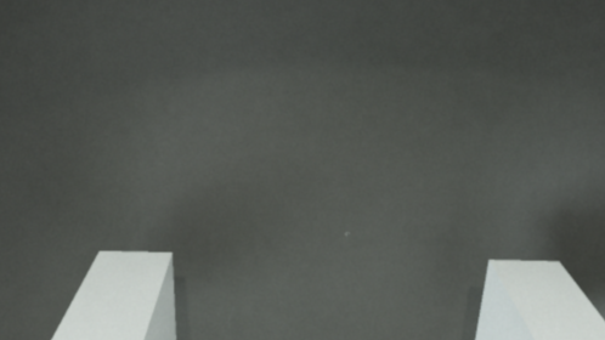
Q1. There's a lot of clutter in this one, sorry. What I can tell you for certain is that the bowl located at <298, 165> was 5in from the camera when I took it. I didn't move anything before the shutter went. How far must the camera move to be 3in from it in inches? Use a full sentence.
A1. That would be 2in.

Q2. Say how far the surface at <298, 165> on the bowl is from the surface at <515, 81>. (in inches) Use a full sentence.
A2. Measured in 3D, the distance from the surface at <298, 165> on the bowl to the surface at <515, 81> is 1.7in.

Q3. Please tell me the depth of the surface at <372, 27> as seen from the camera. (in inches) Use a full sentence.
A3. The surface at <372, 27> is at a depth of 4.3in.

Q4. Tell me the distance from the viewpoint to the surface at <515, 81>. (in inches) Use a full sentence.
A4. The scene depth at the surface at <515, 81> is 4.4in.

